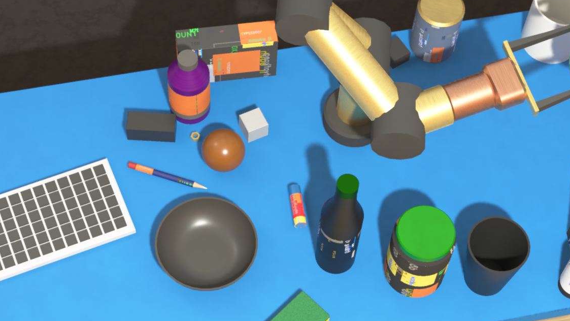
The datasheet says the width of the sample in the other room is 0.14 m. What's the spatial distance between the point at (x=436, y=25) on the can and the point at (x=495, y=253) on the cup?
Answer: 0.36 m
